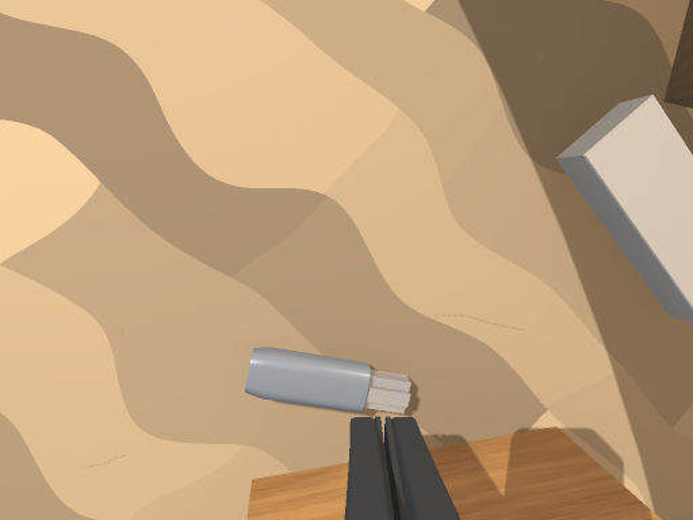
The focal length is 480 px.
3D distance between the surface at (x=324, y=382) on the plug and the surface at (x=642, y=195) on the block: 12.3 centimetres.
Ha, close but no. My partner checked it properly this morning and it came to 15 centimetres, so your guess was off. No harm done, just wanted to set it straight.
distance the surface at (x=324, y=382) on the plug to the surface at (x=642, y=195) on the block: 15 centimetres.
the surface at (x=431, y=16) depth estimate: 19.4 centimetres.
